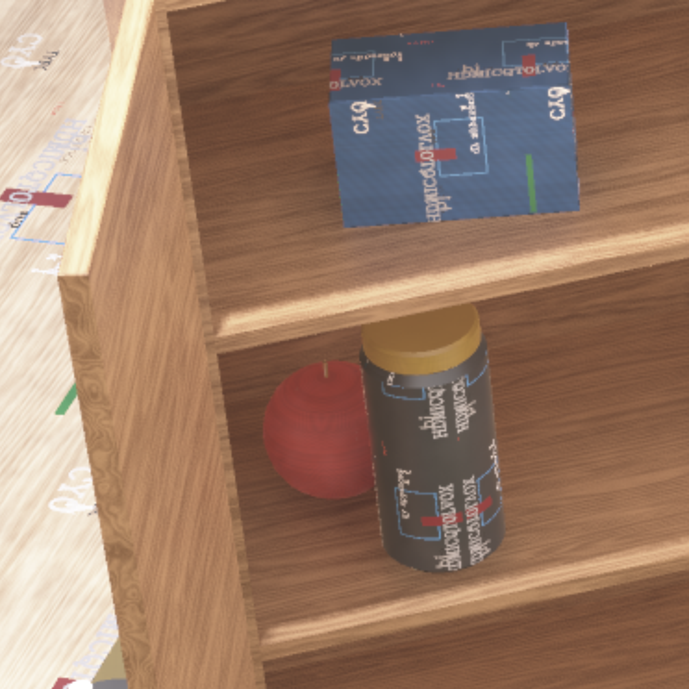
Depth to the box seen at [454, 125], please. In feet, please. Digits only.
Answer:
7.3
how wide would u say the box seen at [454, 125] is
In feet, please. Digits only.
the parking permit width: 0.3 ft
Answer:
0.4
